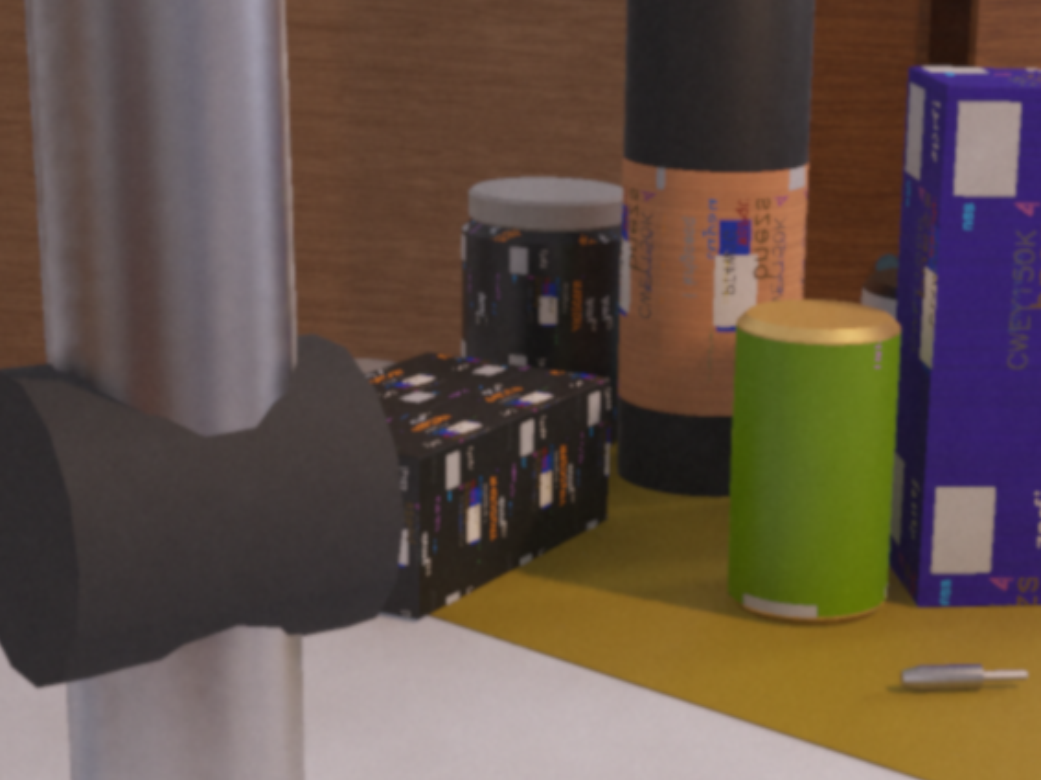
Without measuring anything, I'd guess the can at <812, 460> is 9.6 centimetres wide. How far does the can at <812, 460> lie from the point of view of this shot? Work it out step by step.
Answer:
Real span: about 6.4 cm
Endpoints: (732, 459), (892, 466)
Span in the image = sqrt((892 - 732)^2 + (466 - 459)^2) = 160 px
Focal length: about 2350 px
Distance from the camera = focal length * real span / span in the image = 2350 * 6.4 / 160 = 94.0 cm
